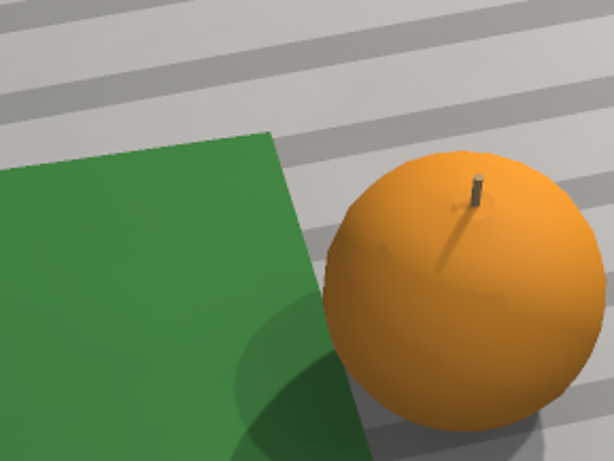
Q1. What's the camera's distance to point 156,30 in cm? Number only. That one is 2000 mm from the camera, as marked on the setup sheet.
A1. 200

